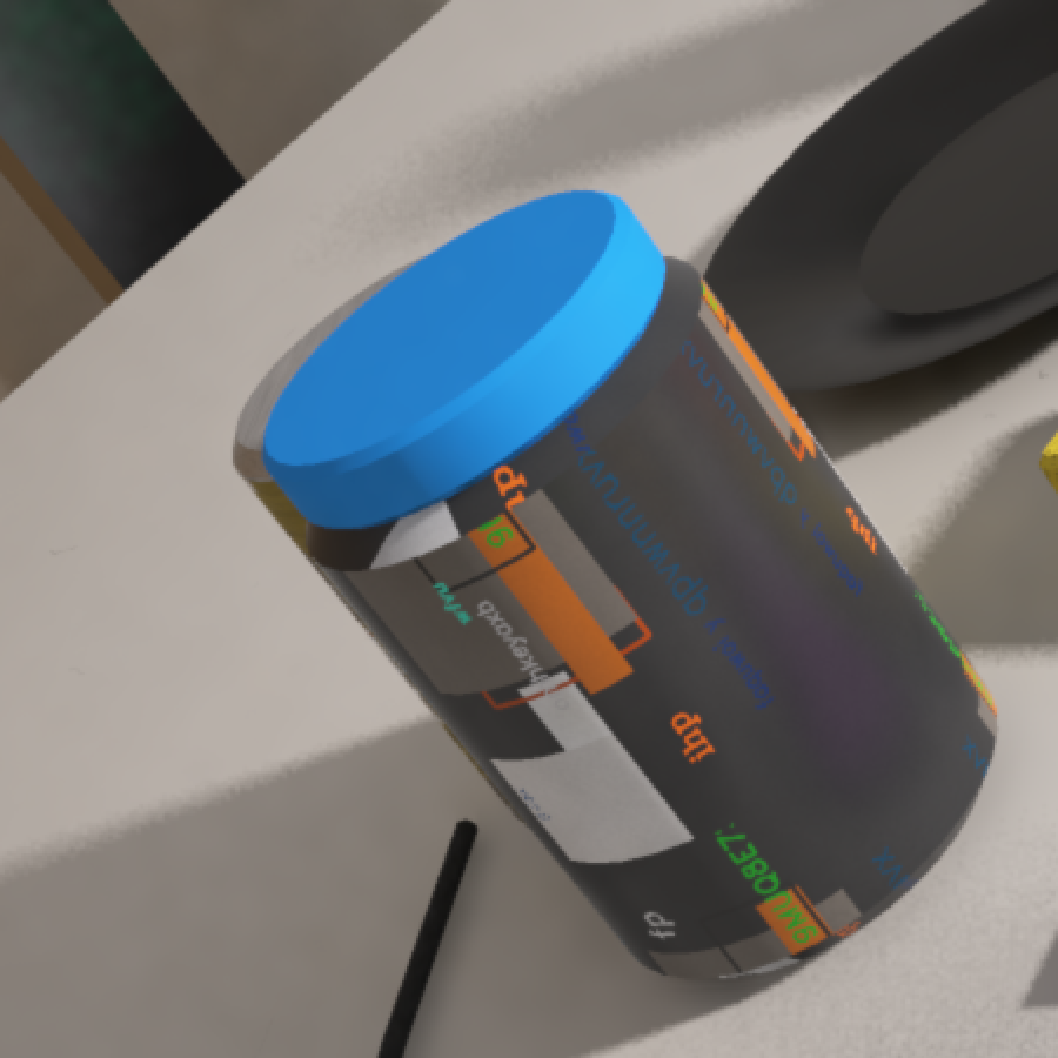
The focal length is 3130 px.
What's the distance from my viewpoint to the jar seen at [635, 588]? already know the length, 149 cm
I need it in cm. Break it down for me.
149 cm can't be right, so I'll go by the picture.
Real size: about 14.9 cm
Edge pixels: (404, 271), (863, 925)
Size in the image = sqrt((863 - 404)^2 + (925 - 271)^2) = 799 px
Depth = focal length * real size / size in the image = 3130 * 14.9 / 799 = 58.4 cm
